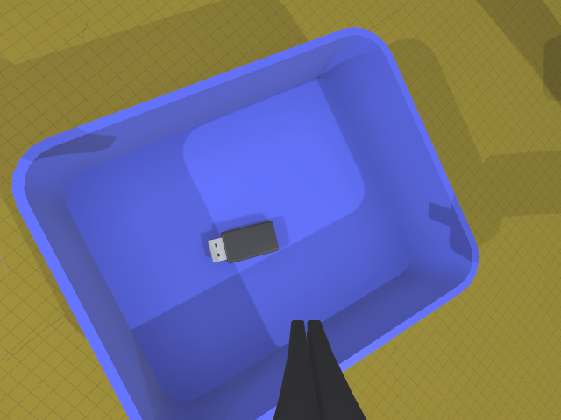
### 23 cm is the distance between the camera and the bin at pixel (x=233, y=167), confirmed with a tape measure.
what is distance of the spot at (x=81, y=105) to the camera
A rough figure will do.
21 cm.

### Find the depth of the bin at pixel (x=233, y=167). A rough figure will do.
The camera is 23 cm from the bin at pixel (x=233, y=167).

